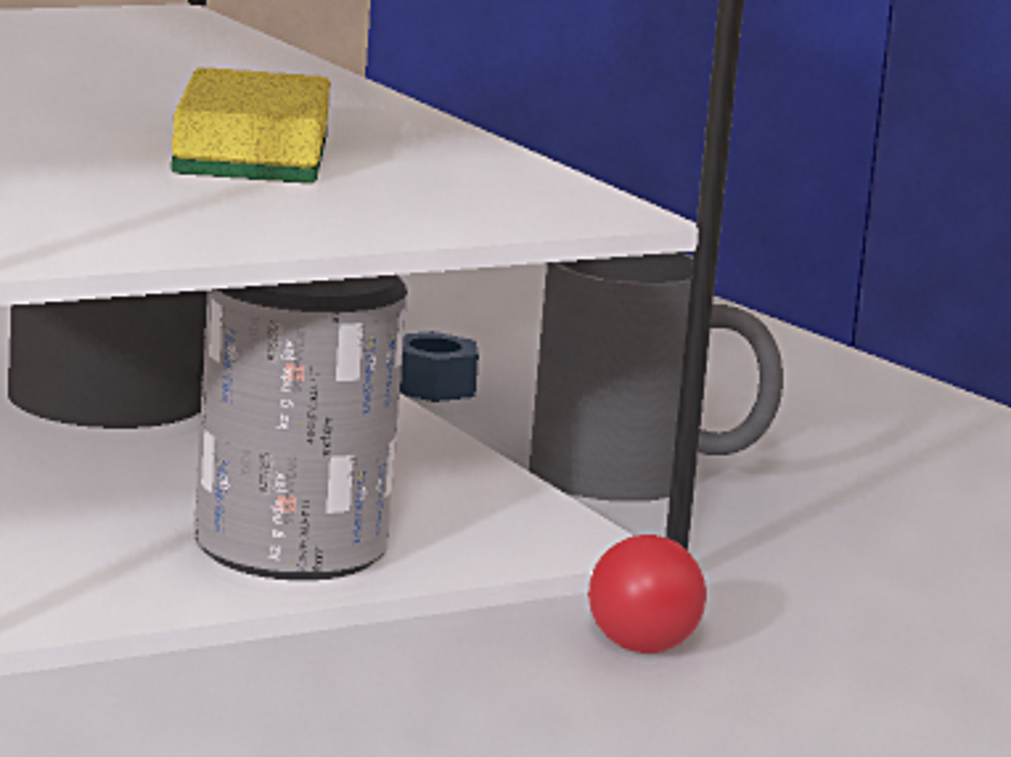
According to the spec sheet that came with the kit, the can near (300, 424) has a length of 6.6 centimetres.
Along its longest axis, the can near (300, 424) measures 6.6 centimetres.
